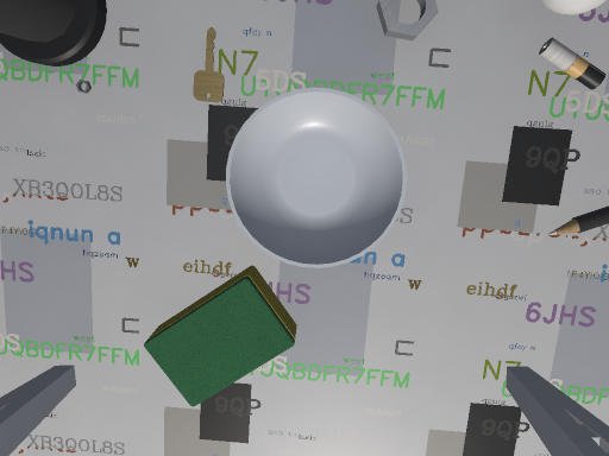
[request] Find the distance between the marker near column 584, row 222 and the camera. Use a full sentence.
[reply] The z-distance from the camera to the marker near column 584, row 222 is 0.388 metres.
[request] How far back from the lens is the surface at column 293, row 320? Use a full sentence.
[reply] In camera coordinates, the surface at column 293, row 320 has a depth of 0.426 metres.
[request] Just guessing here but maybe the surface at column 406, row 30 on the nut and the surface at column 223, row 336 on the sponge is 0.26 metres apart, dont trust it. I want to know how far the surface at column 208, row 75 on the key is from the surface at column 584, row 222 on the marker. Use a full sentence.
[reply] Taking depth into account, the surface at column 208, row 75 on the key and the surface at column 584, row 222 on the marker are 0.323 metres apart.
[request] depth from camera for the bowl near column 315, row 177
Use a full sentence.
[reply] The distance between the lens and the bowl near column 315, row 177 is 0.398 metres.
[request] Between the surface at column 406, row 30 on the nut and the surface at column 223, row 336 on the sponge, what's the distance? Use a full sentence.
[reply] The Euclidean distance from the surface at column 406, row 30 on the nut to the surface at column 223, row 336 on the sponge measures 0.277 metres.
